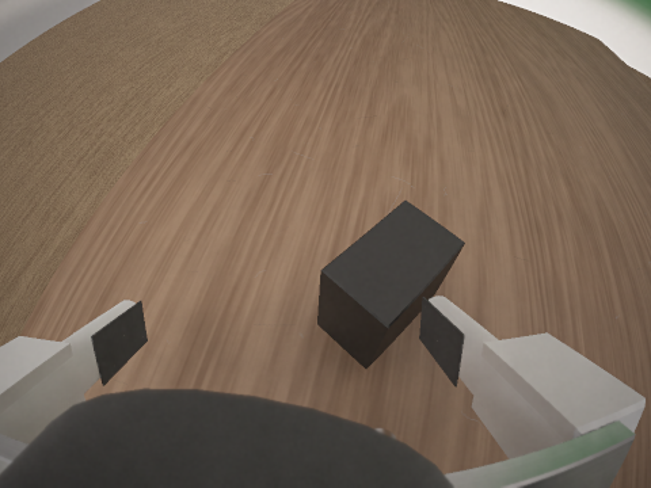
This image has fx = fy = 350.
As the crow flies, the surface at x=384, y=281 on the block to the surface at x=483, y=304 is 9.2 cm.
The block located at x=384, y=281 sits 13.6 cm from the camera.
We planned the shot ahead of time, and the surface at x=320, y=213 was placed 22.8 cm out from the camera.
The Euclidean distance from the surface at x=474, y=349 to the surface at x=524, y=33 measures 76.1 cm.
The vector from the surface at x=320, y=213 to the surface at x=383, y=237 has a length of 8.6 cm.
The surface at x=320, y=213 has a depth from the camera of 22.8 cm.
